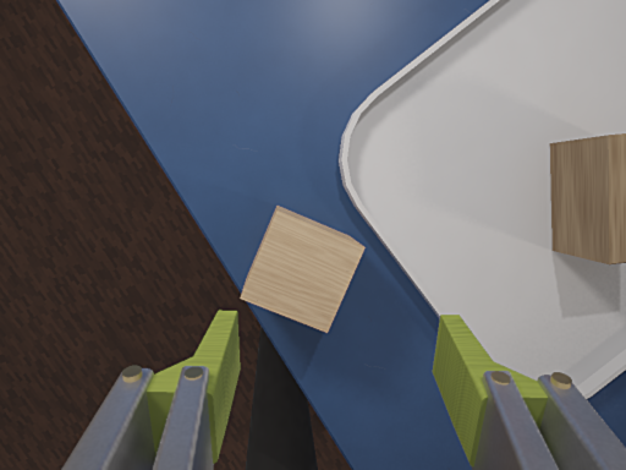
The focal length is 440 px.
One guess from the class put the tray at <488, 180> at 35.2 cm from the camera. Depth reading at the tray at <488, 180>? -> Approx. 33.4 cm.
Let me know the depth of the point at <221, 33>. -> Approx. 30.9 cm.
